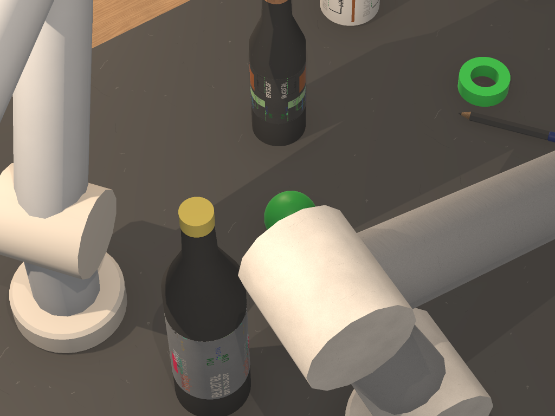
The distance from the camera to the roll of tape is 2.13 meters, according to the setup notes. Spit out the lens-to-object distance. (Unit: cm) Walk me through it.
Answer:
Distance = 213.0 cm (your figure)
No estimate is needed, so the answer is 213.0 cm.
